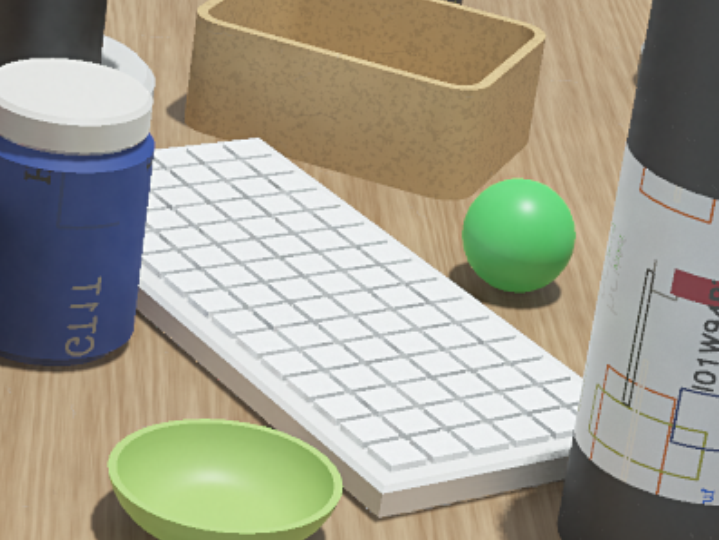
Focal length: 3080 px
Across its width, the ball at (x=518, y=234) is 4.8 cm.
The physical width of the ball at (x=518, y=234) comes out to 4.8 cm.
